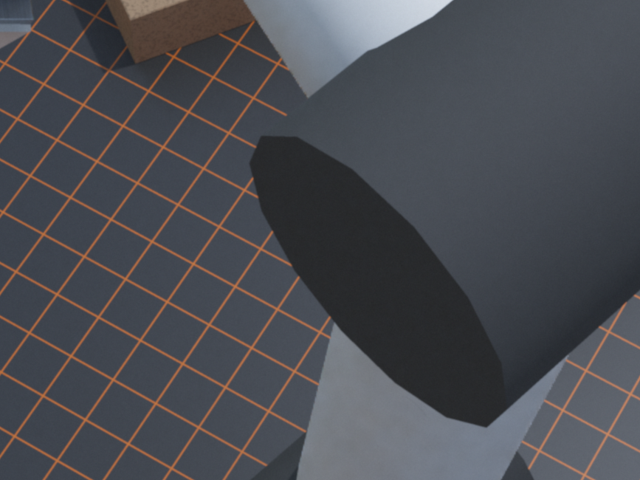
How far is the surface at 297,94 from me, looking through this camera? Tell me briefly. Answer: The surface at 297,94 sits about 1339 mm away.
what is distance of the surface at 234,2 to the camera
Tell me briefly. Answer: Depth: 1335 mm.
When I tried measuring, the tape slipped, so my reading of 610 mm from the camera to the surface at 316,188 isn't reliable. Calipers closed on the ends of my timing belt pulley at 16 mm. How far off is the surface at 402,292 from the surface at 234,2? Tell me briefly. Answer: approx 722 mm
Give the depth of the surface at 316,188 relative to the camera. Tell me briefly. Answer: 635 mm.
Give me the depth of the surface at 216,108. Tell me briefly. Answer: I'd say 1334 mm.
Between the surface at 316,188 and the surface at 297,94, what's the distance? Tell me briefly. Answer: That's roughly 708 mm.
